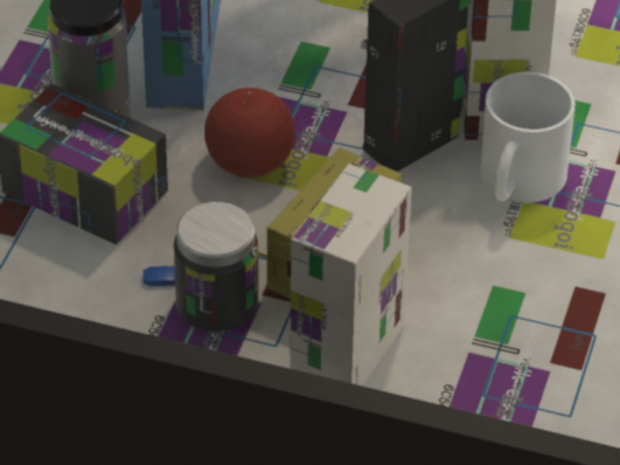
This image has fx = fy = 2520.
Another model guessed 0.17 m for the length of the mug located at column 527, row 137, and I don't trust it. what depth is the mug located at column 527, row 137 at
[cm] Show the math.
Physical size ~ 11.6 cm
Opposite edges: (521, 201), (533, 73)
Size in pixels = sqrt((533 - 521)**2 + (201 - 73)**2) = 129 px
Depth = focal length * physical size / size in pixels = 2520 * 11.6 / 129 = 226.6 cm
